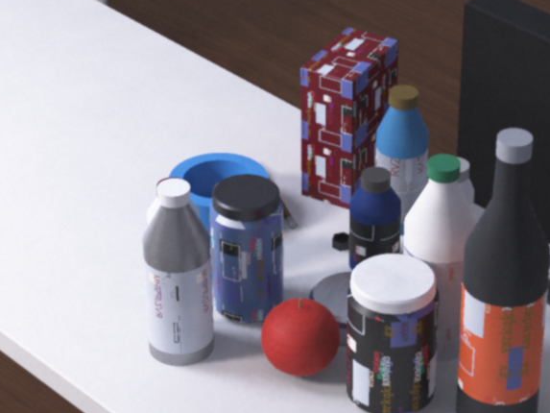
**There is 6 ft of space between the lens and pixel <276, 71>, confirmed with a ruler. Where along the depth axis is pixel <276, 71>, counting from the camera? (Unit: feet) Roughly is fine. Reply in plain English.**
I'll go with the given 6 ft.

